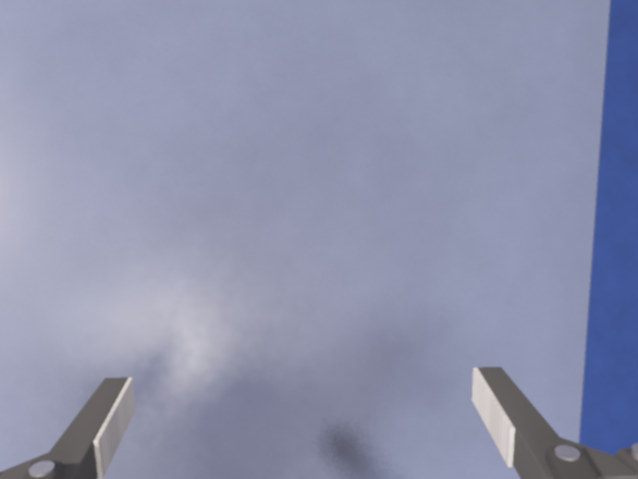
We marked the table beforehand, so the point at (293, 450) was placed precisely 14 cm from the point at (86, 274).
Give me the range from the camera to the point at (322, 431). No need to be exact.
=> Approximately 34 cm.
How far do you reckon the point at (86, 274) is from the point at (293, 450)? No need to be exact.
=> 14 cm.
